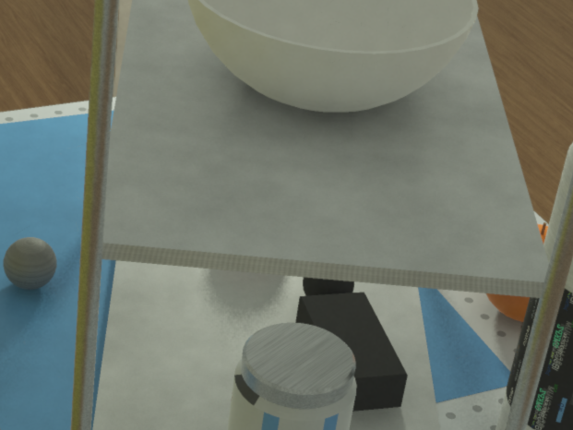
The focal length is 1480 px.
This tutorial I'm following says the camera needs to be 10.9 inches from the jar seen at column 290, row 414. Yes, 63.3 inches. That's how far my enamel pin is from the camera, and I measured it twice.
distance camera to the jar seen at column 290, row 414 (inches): 35.7
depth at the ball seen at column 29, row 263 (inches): 43.6
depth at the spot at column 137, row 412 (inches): 39.9
